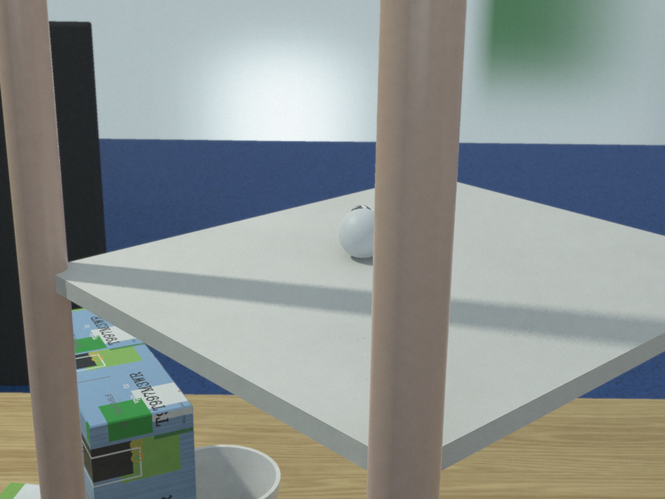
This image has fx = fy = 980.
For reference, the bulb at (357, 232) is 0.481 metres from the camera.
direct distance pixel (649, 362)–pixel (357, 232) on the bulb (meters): 2.559
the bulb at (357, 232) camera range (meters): 0.481
